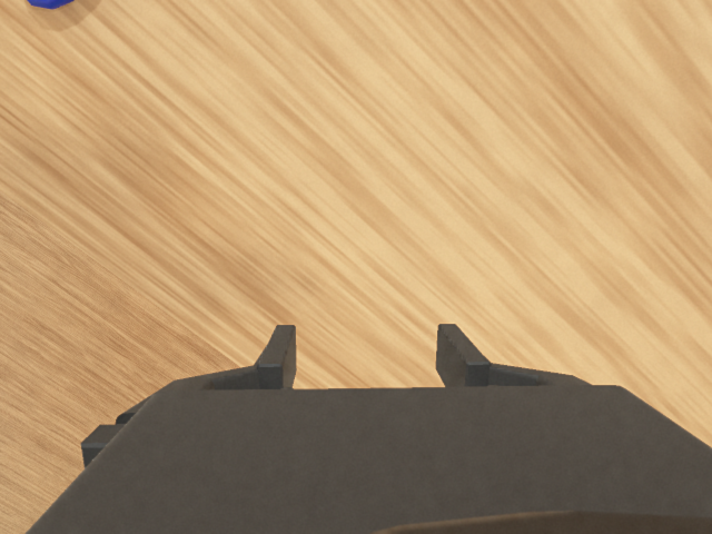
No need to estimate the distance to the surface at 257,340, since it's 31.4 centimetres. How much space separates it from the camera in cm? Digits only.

31.4

